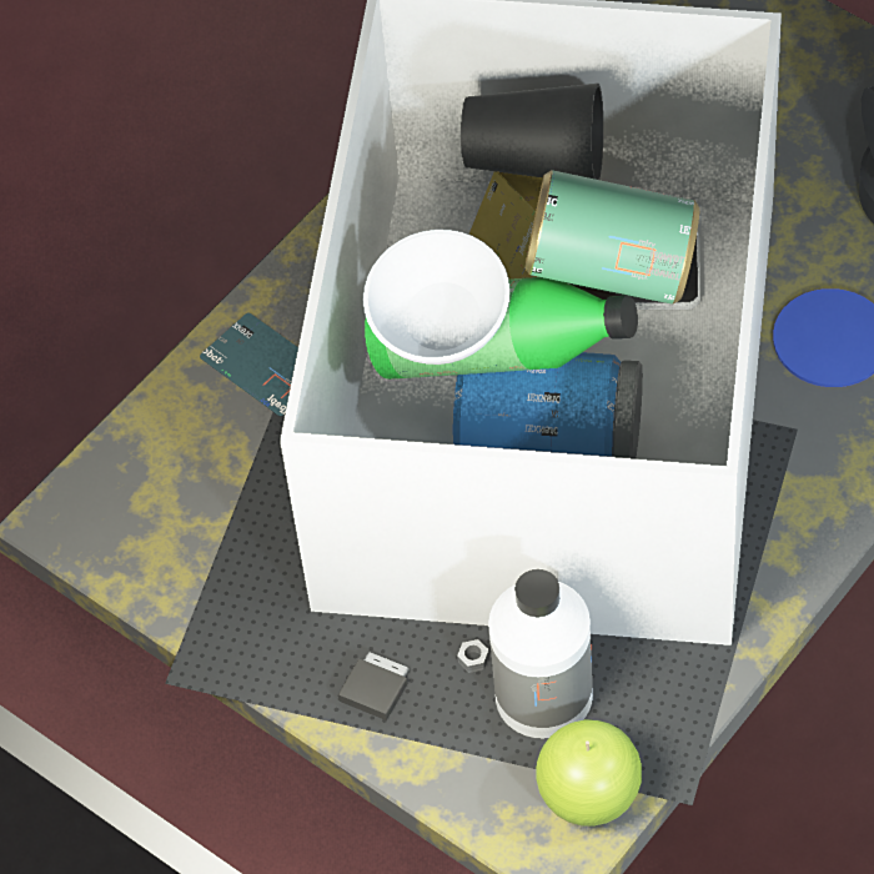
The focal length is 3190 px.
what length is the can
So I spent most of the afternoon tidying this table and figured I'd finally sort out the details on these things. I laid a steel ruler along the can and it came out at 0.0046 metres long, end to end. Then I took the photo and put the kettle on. That 0.0046 metres doesn't fit this picture. I'd estimate 0.11 metres.
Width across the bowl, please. 0.1 metres
